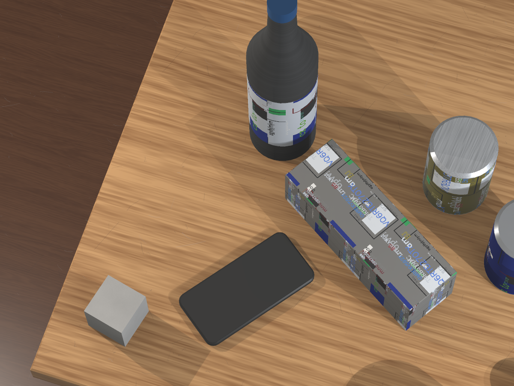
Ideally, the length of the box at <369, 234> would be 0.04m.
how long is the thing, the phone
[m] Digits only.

0.14

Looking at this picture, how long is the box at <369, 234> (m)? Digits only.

0.21

